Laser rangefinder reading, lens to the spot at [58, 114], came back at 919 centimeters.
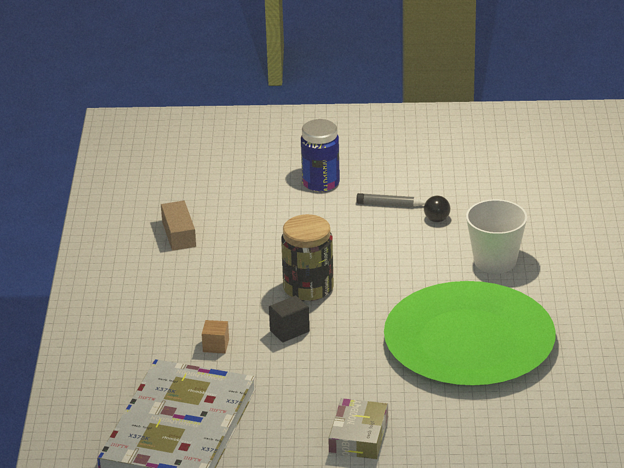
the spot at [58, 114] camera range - 919 centimeters
